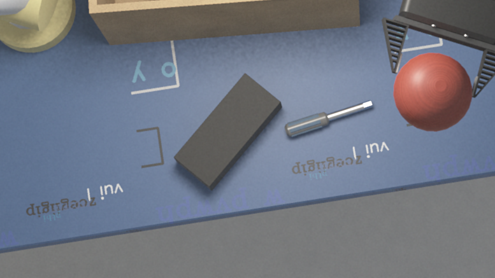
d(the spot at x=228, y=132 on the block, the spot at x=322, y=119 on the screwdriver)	0.11 m
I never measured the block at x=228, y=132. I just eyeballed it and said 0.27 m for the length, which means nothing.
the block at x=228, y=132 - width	0.06 m
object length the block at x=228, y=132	0.13 m
